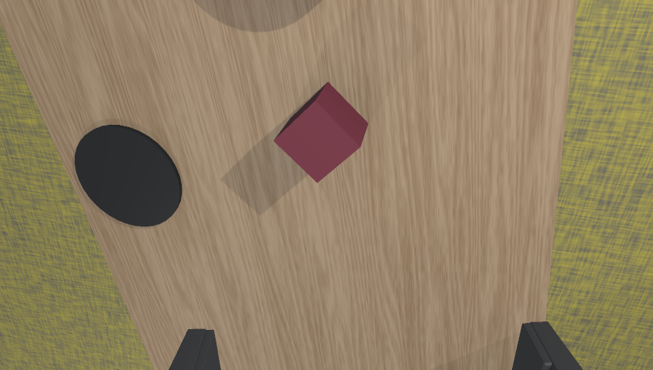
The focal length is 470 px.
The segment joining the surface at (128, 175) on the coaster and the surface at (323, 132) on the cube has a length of 18.8 cm.
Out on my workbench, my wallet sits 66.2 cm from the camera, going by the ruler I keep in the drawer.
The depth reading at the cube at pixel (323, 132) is 29.1 cm.
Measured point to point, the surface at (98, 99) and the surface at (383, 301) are 28.3 cm apart.
